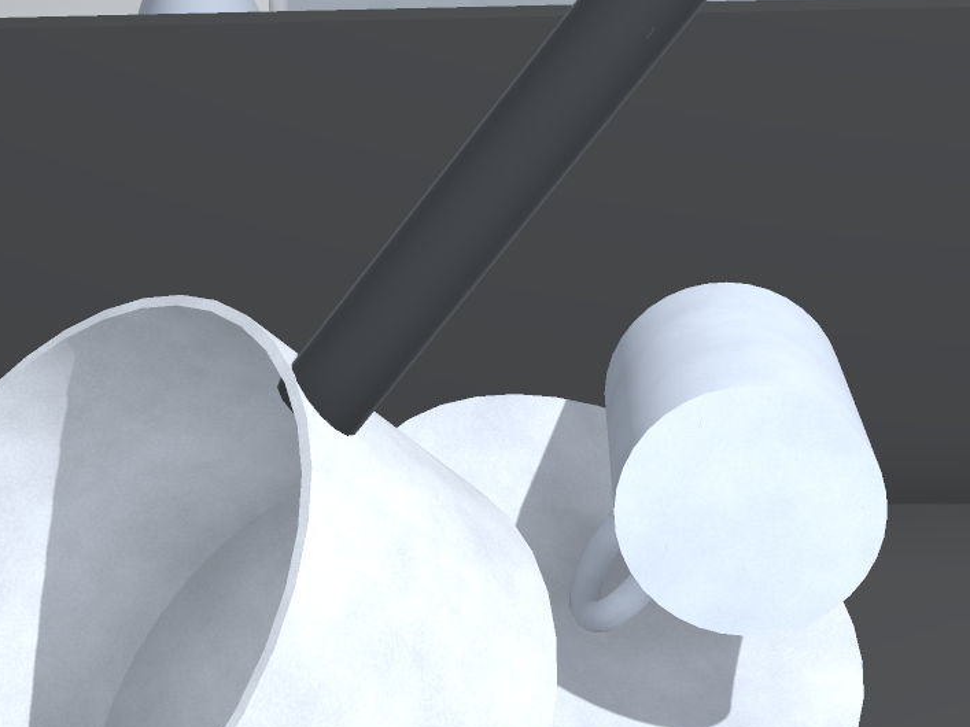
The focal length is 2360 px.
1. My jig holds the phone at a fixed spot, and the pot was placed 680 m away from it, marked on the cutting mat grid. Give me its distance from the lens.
About 679 millimetres, going by the photo. Is 680 m a typo?
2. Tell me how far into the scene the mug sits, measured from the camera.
682 millimetres
